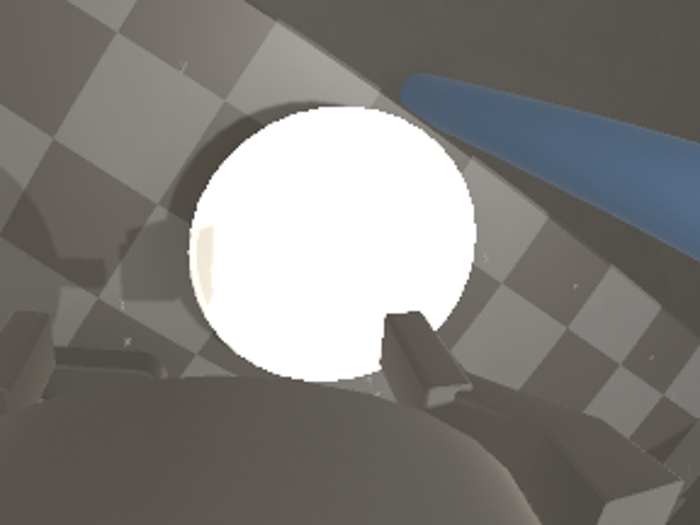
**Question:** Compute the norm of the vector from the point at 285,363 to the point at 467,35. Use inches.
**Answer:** Roughly 40.7 in.

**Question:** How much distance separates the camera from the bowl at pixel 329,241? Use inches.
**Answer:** Roughly 11.3 in.

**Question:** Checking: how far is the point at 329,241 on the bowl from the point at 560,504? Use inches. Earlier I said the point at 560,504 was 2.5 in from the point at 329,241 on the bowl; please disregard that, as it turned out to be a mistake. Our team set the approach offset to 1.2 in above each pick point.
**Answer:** Roughly 7.8 in.

